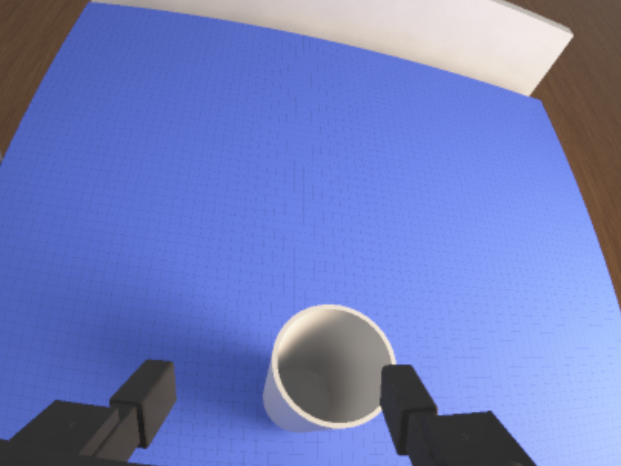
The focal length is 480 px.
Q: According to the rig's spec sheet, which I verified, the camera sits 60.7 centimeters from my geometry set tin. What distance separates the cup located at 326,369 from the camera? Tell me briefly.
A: Roughly 35.4 centimeters.
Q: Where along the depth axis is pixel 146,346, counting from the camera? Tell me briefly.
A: Close to 34.3 centimeters.
